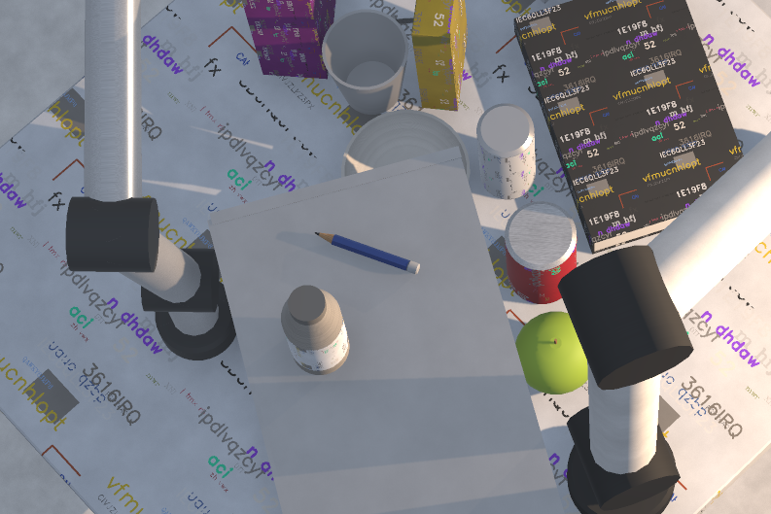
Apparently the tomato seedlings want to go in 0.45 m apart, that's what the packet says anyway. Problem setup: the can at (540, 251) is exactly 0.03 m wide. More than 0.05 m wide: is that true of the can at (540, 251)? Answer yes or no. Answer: No.
